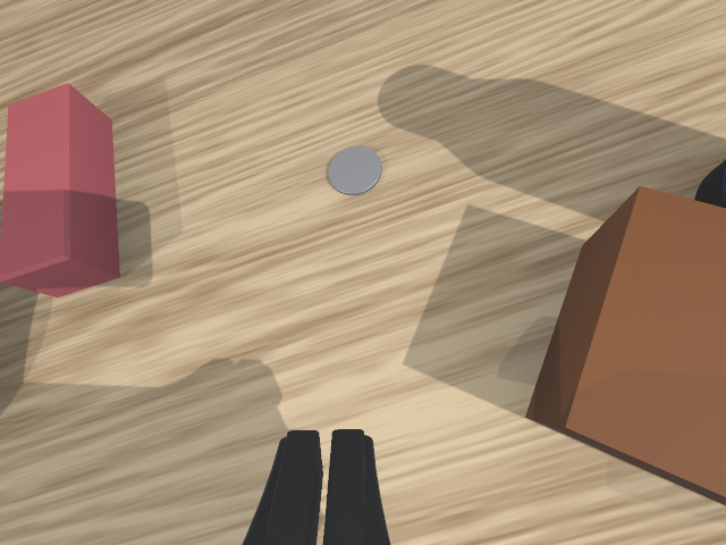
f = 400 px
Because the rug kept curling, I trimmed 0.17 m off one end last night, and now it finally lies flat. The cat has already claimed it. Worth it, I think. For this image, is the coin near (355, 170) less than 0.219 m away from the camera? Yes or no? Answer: yes
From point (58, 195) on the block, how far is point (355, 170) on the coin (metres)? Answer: 0.117
